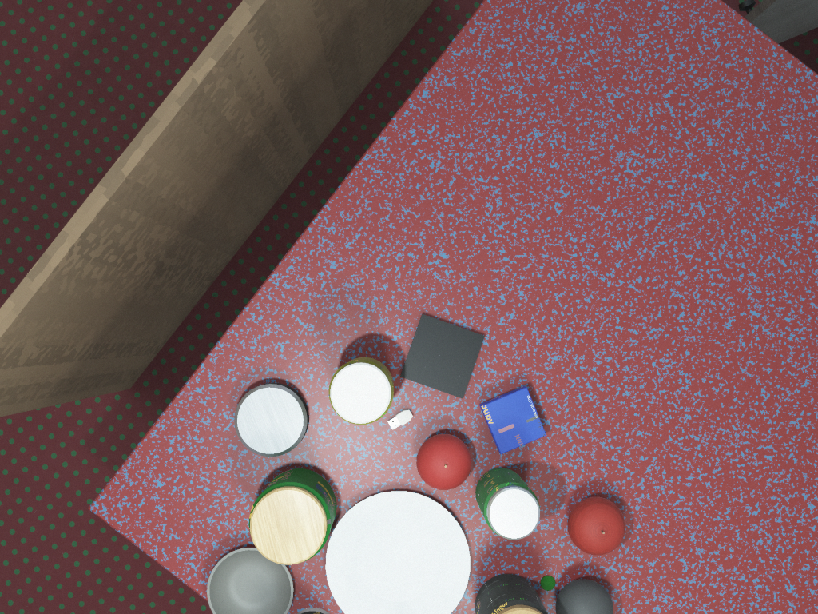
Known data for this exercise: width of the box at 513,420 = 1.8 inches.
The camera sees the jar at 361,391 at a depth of 33.1 inches.
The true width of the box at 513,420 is 1.8 inches.
